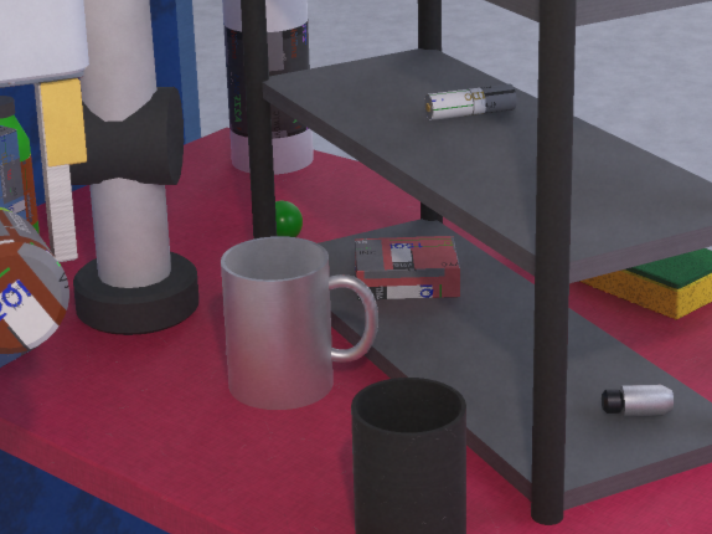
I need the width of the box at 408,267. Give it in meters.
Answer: 0.086 m
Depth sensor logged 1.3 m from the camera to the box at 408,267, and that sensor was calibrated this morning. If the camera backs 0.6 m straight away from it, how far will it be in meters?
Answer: 1.9 m
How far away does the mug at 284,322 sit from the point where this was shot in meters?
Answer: 1.15 m
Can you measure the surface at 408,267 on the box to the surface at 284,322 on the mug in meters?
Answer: 0.186 m
